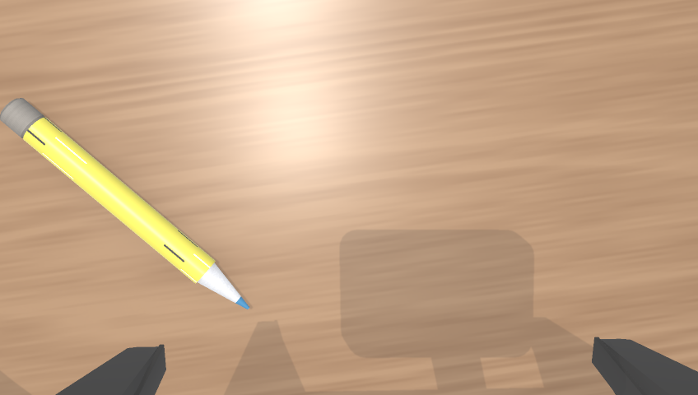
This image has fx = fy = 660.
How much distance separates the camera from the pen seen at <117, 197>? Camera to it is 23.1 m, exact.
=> I think there's been a mix-up: it looks like 23.1cm, not 23.1 m.
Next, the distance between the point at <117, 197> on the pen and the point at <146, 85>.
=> 4.2cm
